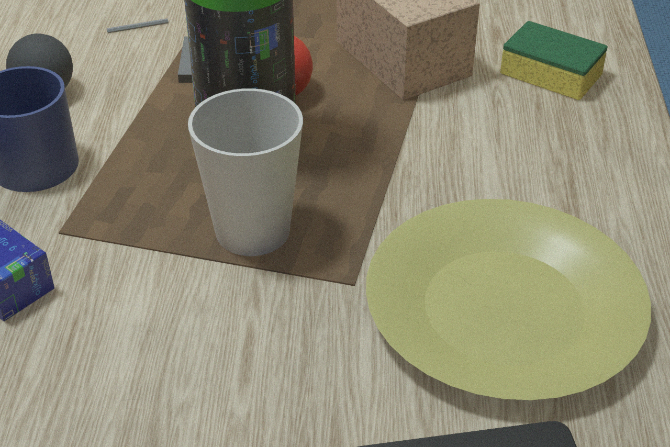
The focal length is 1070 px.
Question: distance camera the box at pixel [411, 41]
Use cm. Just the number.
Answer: 96.8

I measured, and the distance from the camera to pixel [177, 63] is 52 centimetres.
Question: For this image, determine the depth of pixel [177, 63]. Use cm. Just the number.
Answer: 52

